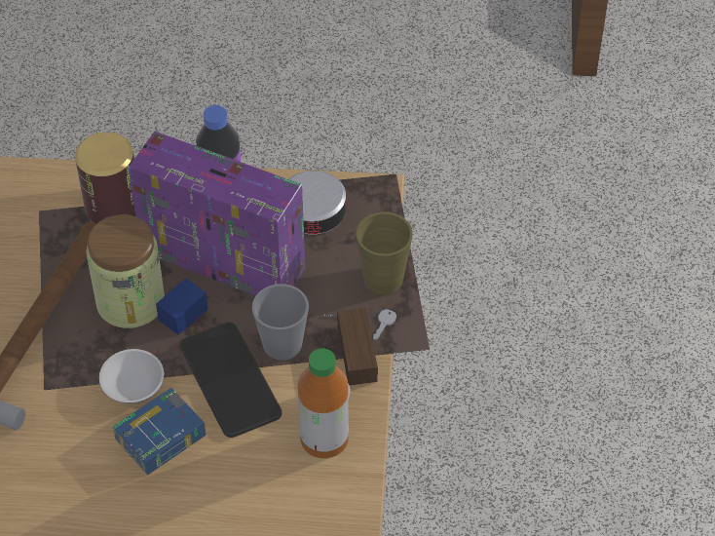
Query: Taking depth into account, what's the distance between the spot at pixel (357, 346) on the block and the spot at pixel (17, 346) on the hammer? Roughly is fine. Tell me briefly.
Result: Estimated: 0.4 metres.
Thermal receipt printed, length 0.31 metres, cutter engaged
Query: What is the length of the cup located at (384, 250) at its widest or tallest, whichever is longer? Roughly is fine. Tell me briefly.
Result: It measures roughly 0.1 metres.
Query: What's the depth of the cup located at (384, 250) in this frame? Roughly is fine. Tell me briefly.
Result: Its depth is about 2.2 metres.
